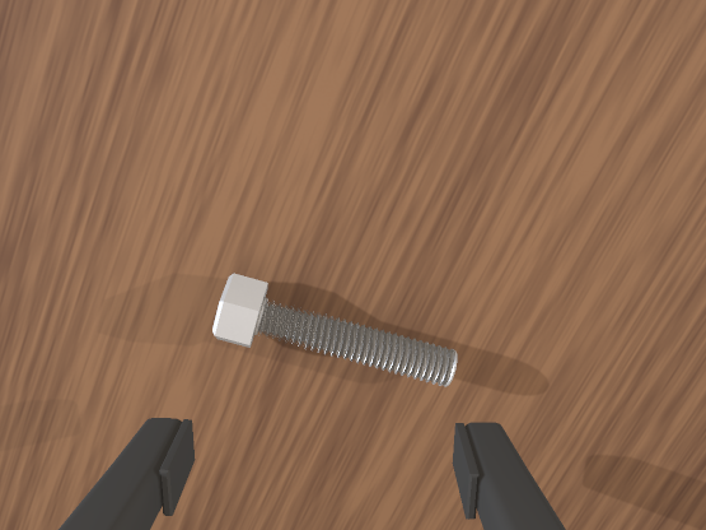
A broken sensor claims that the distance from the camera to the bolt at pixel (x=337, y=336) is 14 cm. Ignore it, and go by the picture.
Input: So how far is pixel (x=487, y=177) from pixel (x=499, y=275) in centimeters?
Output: 3.1
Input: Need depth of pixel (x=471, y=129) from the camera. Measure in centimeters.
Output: 18.3
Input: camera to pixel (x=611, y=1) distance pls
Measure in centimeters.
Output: 17.3
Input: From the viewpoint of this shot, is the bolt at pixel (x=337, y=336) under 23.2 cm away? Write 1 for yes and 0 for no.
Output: 1
